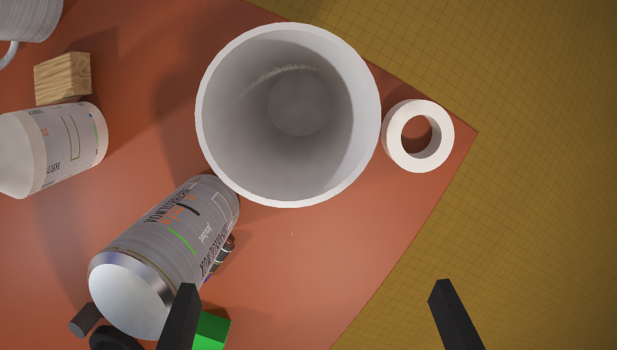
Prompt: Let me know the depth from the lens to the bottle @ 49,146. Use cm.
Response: 15.5

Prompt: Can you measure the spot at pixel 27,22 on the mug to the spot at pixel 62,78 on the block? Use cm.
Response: 7.2

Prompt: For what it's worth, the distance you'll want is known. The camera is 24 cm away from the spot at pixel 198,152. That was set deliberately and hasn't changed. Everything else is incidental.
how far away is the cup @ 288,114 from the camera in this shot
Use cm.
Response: 22.7

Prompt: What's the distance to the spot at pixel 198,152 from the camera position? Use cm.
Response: 24

